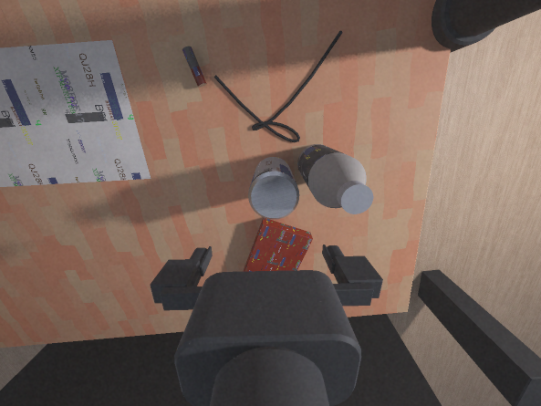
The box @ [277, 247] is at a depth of 0.395 metres.
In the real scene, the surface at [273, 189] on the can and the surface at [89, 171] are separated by 0.354 metres, point to point.
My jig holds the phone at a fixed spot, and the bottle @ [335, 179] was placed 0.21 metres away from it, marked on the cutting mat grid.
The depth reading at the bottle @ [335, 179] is 0.21 metres.
